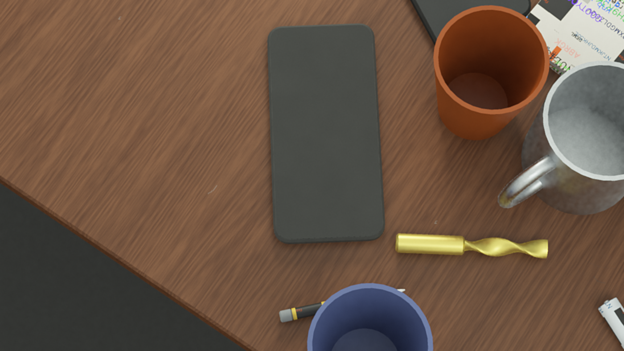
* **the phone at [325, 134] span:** 15.7 centimetres
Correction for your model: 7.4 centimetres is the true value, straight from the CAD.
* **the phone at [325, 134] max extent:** 7.4 centimetres
